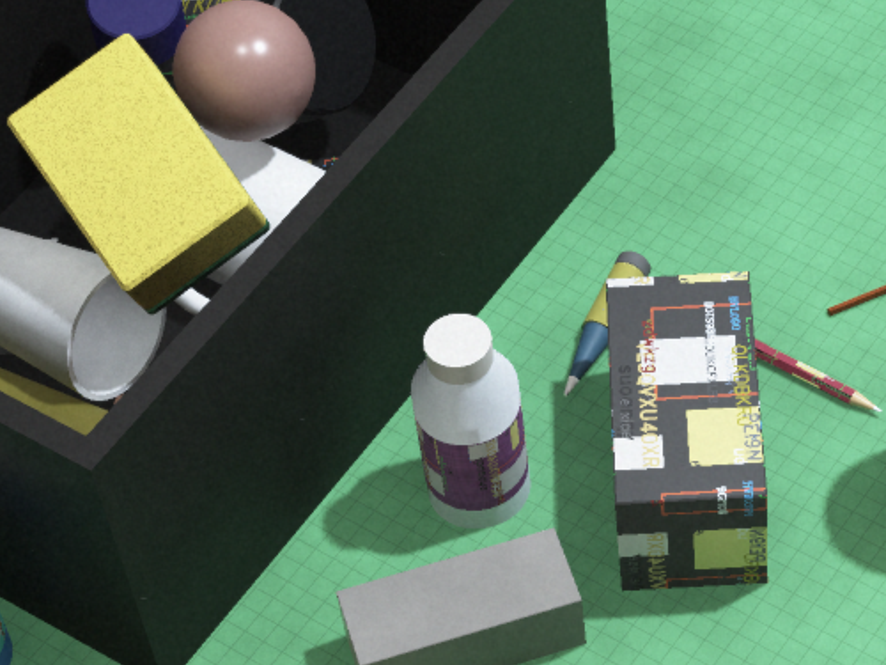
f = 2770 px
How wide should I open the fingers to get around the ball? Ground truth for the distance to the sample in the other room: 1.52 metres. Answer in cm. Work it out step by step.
Depth ~ 129.1 cm
Endpoints: (174, 70), (314, 70)
Apparent size = 314 - 174 = 140 px
Real size = depth * apparent size / focal length = 129.1 * 140 / 2770 = 6.5 cm
